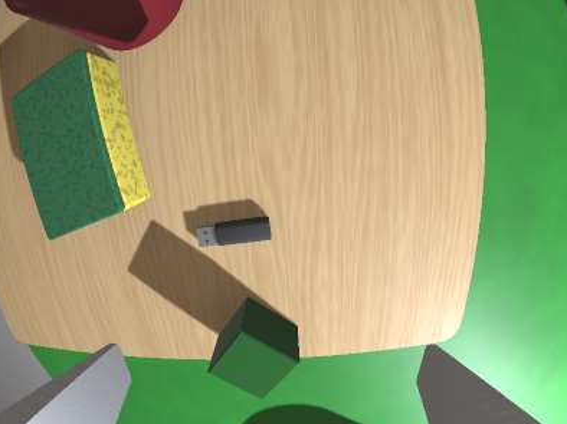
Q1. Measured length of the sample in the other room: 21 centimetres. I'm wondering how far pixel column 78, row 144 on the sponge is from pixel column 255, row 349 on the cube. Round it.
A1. 15 centimetres

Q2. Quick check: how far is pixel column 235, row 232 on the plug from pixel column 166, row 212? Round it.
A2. 5 centimetres

